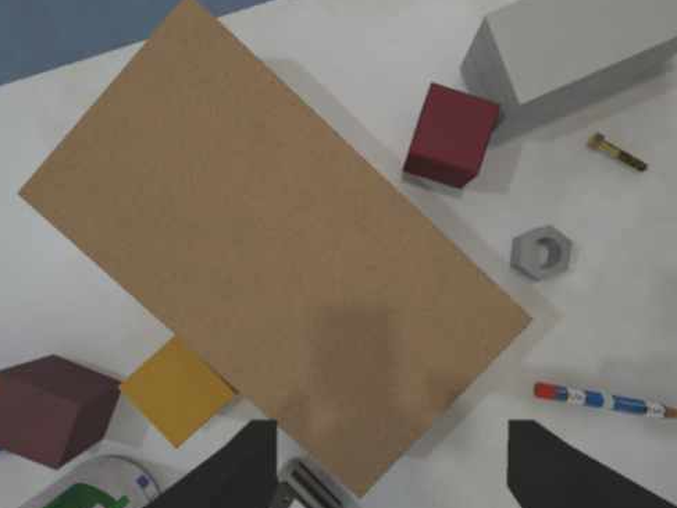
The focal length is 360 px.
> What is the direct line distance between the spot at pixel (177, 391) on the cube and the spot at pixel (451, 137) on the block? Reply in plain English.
Measured in 3D, the distance from the spot at pixel (177, 391) on the cube to the spot at pixel (451, 137) on the block is 21.3 cm.
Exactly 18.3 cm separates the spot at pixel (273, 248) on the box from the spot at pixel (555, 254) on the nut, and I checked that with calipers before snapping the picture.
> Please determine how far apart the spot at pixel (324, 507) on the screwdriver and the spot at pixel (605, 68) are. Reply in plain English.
The 3D distance between the spot at pixel (324, 507) on the screwdriver and the spot at pixel (605, 68) comes to 31.4 cm.
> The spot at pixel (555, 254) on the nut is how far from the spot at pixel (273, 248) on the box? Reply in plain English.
The distance from the spot at pixel (273, 248) on the box to the spot at pixel (555, 254) on the nut is 18.3 cm.
